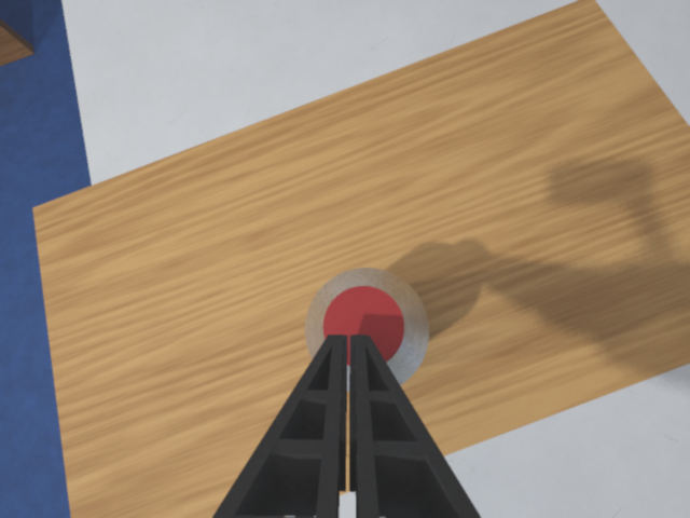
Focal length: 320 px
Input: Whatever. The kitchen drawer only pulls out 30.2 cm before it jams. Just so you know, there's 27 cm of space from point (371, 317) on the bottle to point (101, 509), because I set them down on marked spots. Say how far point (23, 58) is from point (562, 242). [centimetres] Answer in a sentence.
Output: I get 237 cm.
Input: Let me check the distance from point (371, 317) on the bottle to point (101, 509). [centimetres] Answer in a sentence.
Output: That's given as 27 cm.
